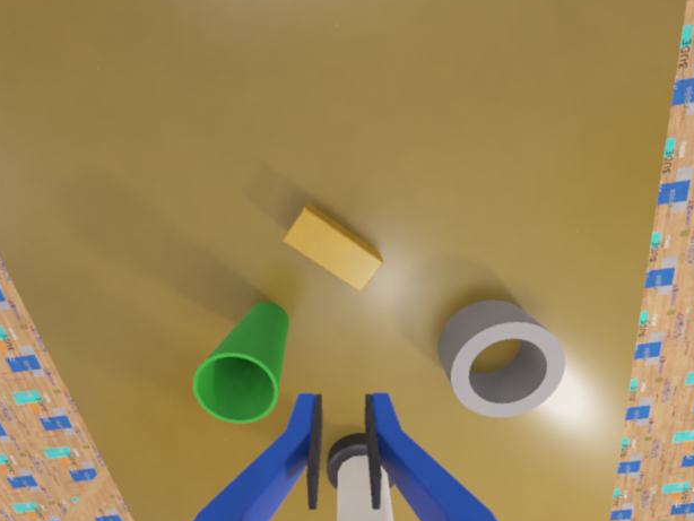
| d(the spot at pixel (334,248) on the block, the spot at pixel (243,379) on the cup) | 15 cm. |
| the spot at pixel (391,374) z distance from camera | 37 cm. |
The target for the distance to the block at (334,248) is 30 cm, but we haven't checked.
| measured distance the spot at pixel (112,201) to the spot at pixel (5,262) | 14 cm. |
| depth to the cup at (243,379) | 29 cm. |
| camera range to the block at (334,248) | 28 cm. |
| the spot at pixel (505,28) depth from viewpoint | 26 cm. |
